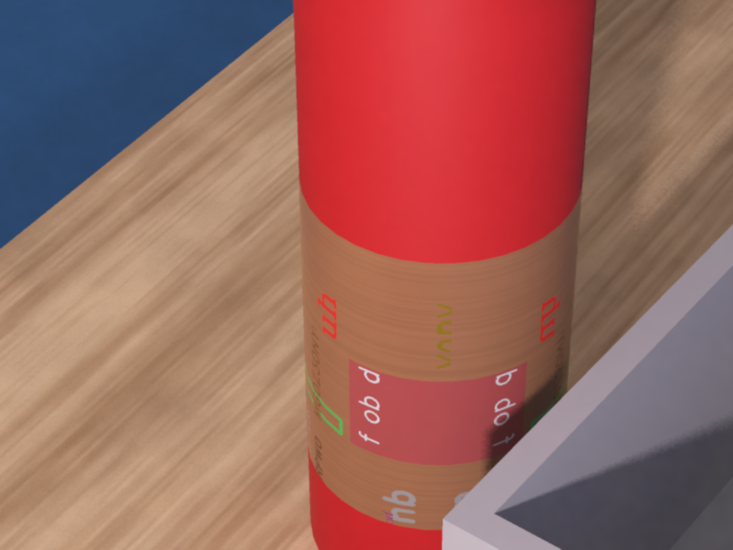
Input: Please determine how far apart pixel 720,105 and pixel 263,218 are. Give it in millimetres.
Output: 216 mm.
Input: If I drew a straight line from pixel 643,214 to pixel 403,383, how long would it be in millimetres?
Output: 259 mm.
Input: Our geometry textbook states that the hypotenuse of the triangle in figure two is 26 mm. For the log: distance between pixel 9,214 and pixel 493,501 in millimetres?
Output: 1403 mm.
